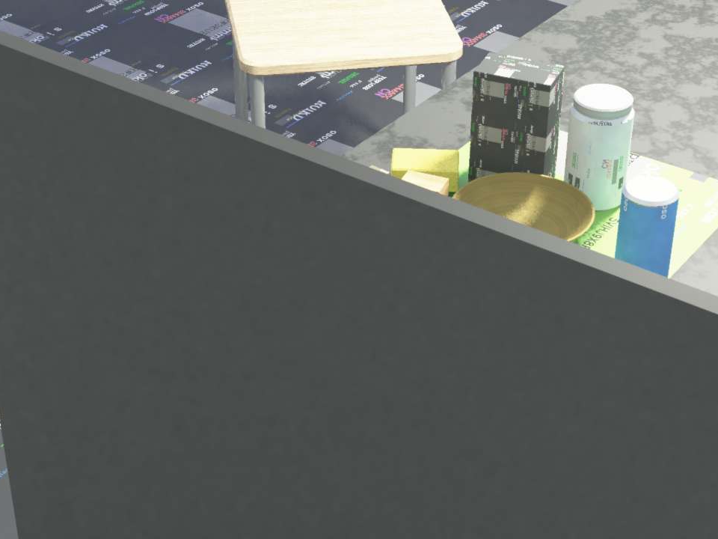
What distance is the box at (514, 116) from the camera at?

roughly 199 centimetres

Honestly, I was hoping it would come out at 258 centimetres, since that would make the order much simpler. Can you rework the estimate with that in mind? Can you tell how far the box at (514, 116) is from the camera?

roughly 199 centimetres

